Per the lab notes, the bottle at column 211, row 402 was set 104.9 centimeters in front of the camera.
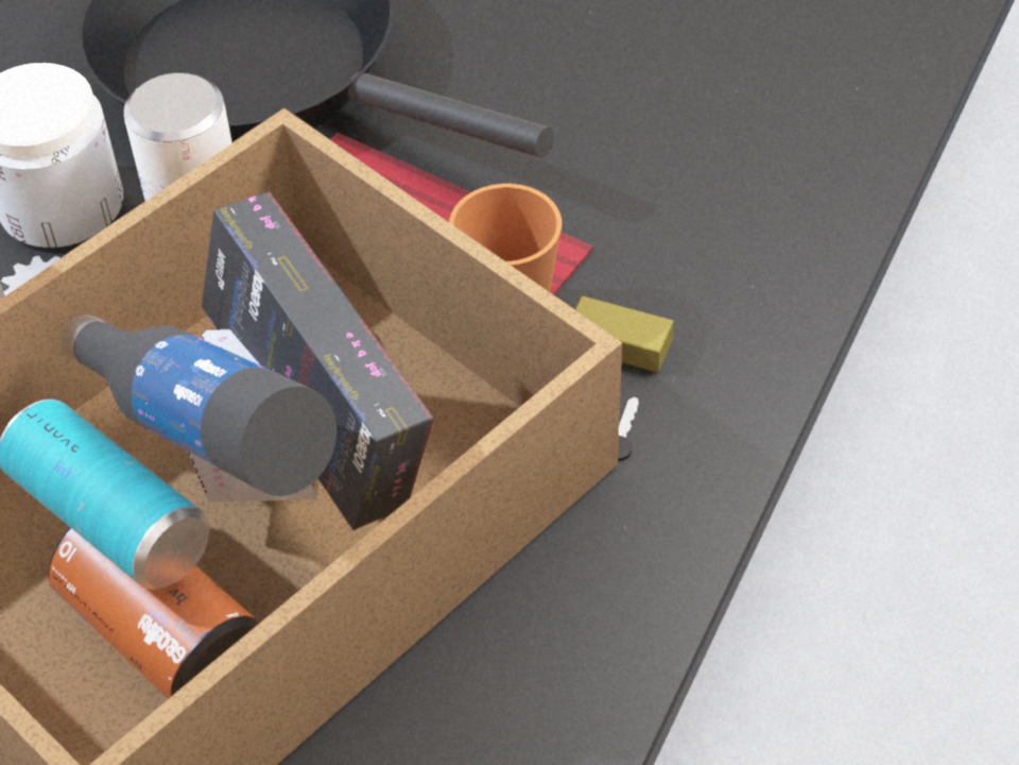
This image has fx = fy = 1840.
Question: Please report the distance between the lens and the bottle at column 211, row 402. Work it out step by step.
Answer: Distance = 104.9 cm (from the question)
There's nothing to calculate: the depth is 104.9 cm.
